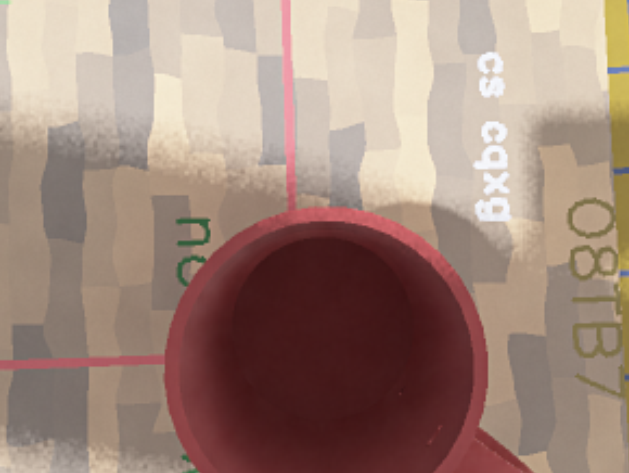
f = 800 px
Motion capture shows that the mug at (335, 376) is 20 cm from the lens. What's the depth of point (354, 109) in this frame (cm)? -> 20.5 cm
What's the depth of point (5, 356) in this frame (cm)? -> 20.3 cm
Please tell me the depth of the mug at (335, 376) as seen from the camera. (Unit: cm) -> 20 cm
